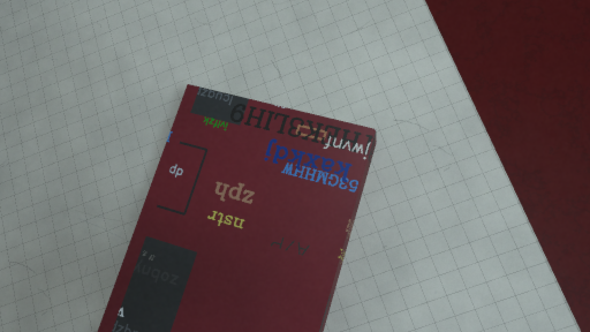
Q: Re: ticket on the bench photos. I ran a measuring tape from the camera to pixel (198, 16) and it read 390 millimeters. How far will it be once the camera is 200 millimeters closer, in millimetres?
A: 190
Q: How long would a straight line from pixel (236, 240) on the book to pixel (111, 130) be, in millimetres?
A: 137
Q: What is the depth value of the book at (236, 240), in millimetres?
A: 315
